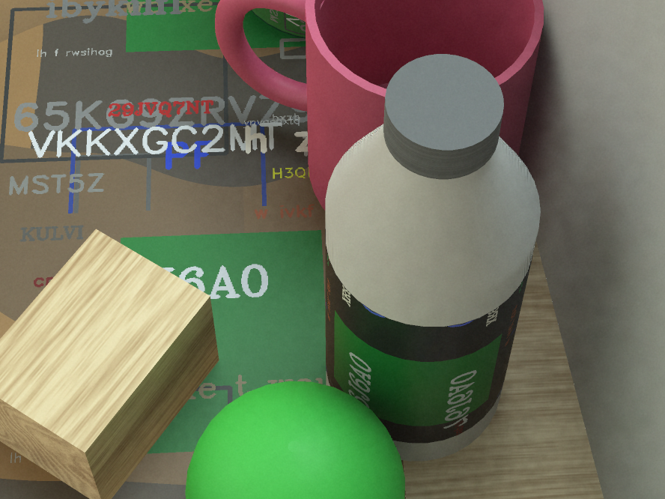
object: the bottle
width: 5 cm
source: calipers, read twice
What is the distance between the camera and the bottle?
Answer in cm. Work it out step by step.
Physical size ≈ 5.0 cm (as stated)
Opposite edges: (325, 257), (532, 257)
Size in pixels = 532 - 325 = 207 px
Focal length ≈ 1510 px
Distance = focal length * physical size / size in pixels = 1510 * 5.0 / 207 = 36.5 cm
